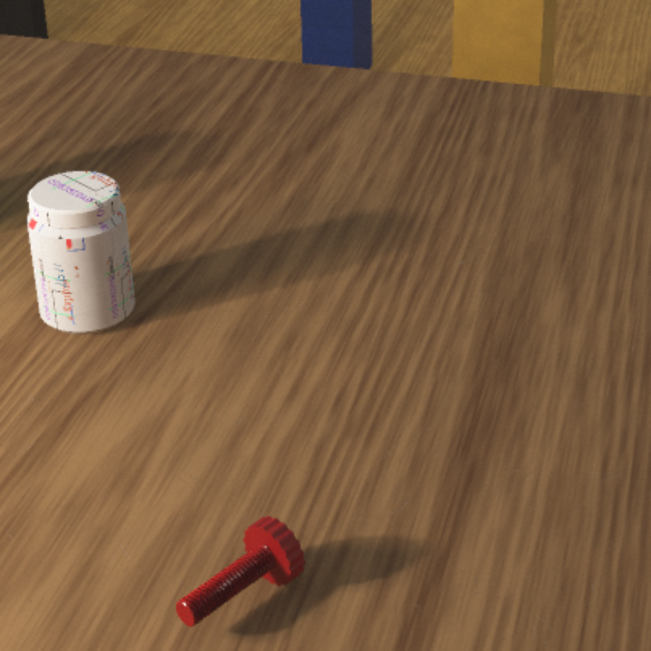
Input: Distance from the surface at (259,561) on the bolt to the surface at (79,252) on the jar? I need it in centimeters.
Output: Somewhere around 29.9 centimeters.
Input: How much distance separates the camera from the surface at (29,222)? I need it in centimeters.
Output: Depth: 102.3 centimeters.
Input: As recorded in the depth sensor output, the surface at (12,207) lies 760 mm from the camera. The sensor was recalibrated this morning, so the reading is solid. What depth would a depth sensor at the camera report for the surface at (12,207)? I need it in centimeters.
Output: 76 centimeters from the camera.
